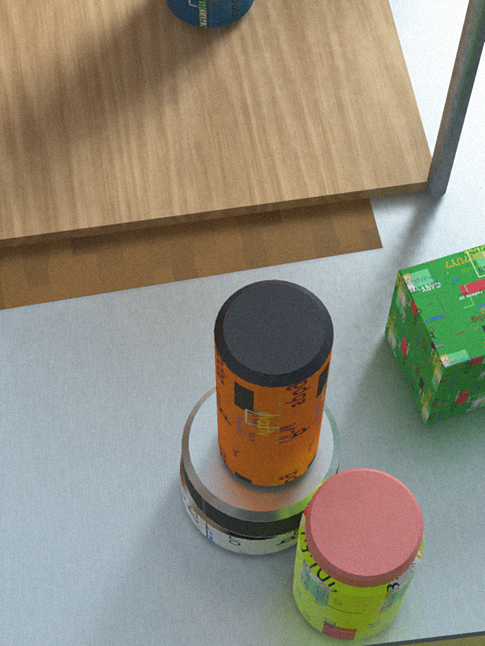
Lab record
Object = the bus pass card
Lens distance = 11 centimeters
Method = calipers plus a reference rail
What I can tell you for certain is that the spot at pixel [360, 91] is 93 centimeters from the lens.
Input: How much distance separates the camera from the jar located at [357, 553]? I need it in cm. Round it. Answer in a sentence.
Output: The camera is 66 centimeters from the jar located at [357, 553].
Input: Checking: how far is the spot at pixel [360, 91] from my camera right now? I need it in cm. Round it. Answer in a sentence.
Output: The answer is 93 centimeters.
